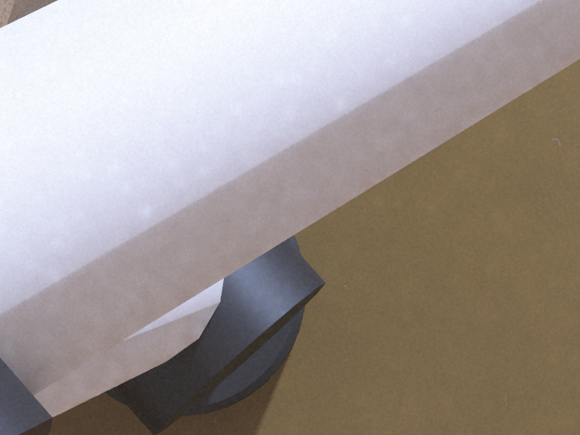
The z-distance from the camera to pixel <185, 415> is 94.1 cm.
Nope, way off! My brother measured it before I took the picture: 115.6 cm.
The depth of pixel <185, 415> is 115.6 cm.
